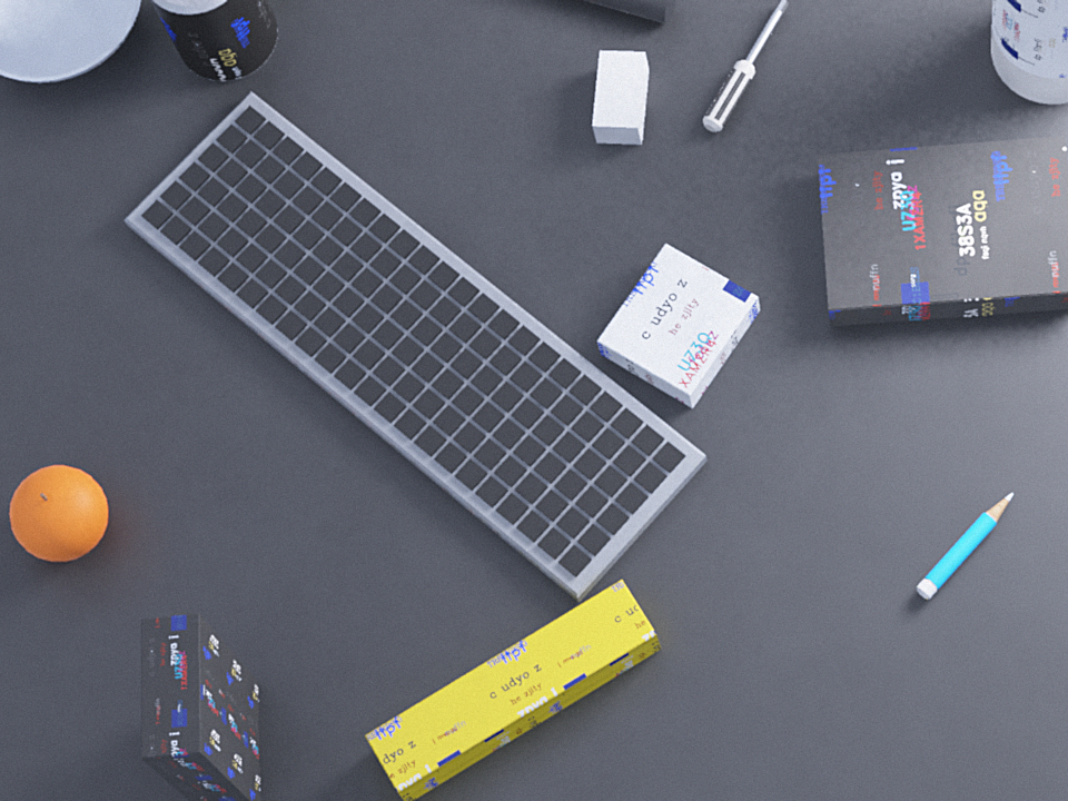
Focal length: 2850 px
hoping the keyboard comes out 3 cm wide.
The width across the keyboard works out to 13 cm.
